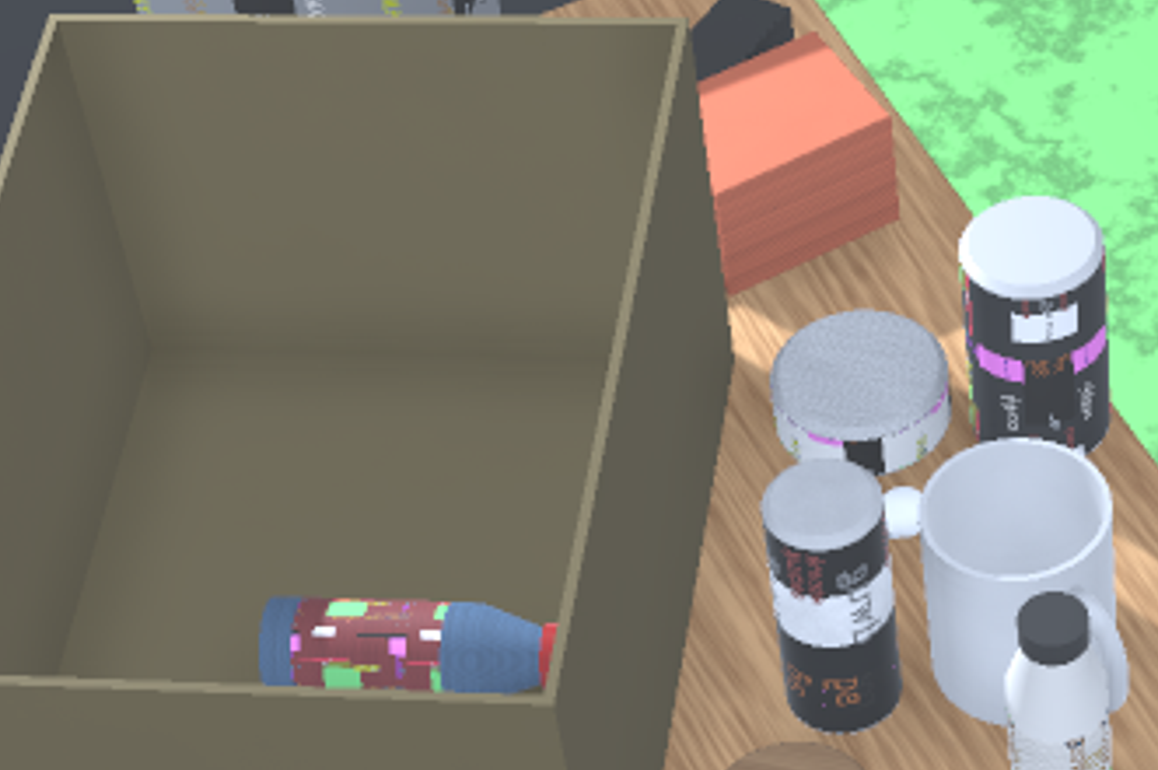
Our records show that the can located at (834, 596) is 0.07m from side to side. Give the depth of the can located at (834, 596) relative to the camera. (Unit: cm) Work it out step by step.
Real size = 7.0 cm, as given
Opposite edges: (775, 602), (890, 590)
Apparent size = √((890 − 775)² + (602 − 590)²) = 116 px
Focal length ≈ 4170 px
Depth = focal length × real size ÷ apparent size = 4170 × 7.0 ÷ 116 = 251.6 cm
